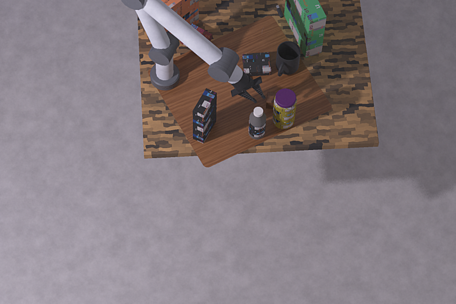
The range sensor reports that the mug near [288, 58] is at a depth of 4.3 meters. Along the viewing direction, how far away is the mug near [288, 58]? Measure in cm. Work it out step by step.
Depth ≈ 430.0 cm (from the question)
No estimate is needed, so the answer is 430.0 cm.
